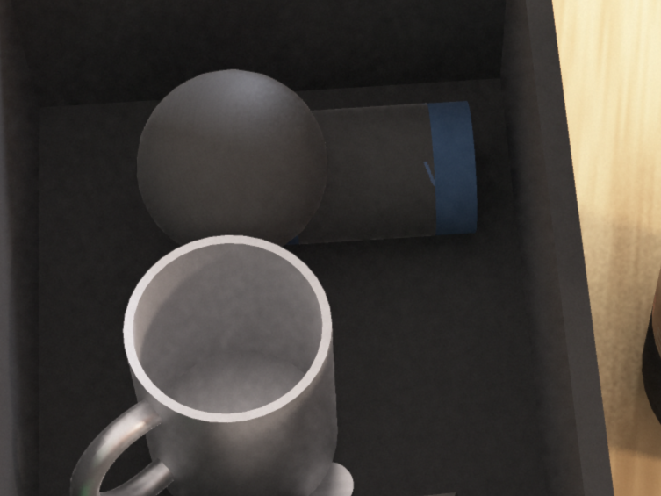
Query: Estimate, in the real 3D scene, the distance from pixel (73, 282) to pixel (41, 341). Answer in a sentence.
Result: Measured in 3D, the distance from pixel (73, 282) to pixel (41, 341) is 0.027 meters.
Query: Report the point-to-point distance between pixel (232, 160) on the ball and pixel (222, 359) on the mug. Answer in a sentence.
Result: As the crow flies, pixel (232, 160) on the ball to pixel (222, 359) on the mug is 0.104 meters.
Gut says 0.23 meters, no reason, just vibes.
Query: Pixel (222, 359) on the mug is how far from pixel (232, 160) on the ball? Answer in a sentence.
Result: Taking depth into account, pixel (232, 160) on the ball and pixel (222, 359) on the mug are 0.104 meters apart.
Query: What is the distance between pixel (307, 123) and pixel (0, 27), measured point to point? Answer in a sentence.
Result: A string stretched from pixel (307, 123) to pixel (0, 27) would measure 0.114 meters.
